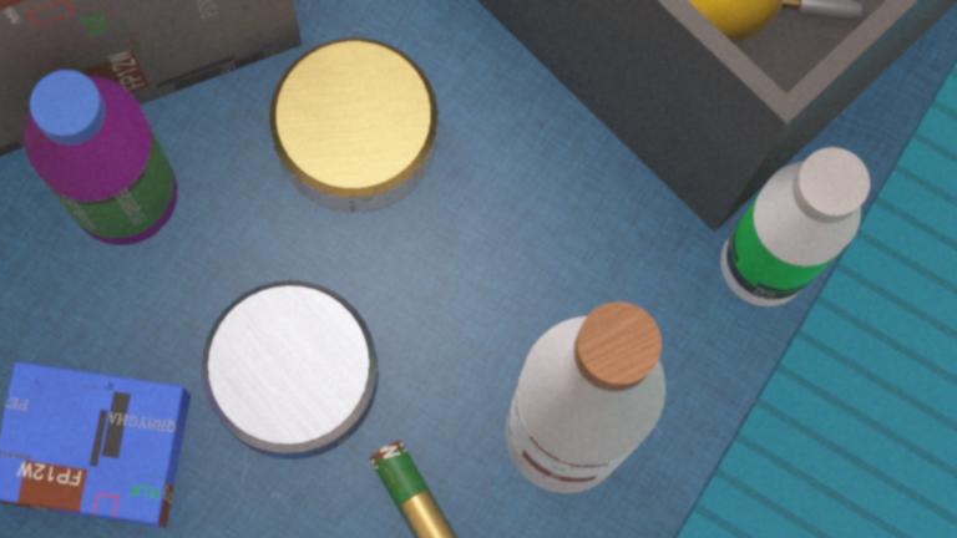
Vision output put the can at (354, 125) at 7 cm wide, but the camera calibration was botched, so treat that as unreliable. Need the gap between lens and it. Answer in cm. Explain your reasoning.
True size ≈ 8.4 cm
Edge pixels: (269, 125), (438, 125)
Apparent size = 438 - 269 = 169 px
Focal length ≈ 1590 px
Distance = focal length × true size / apparent size = 1590 × 8.4 / 169 = 79.0 cm
